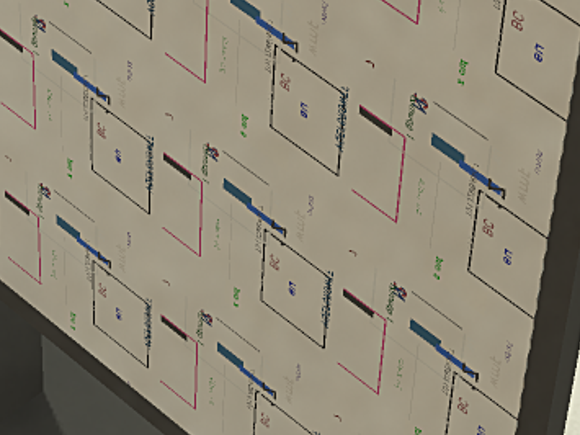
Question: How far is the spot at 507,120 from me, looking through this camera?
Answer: About 0.632 metres.

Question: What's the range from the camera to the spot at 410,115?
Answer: About 0.659 metres.

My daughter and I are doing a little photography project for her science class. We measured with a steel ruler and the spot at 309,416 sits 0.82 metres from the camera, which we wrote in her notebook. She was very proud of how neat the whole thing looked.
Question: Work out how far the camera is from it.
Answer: 0.82 metres.

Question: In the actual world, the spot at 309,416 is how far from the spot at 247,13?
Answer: About 0.144 metres.

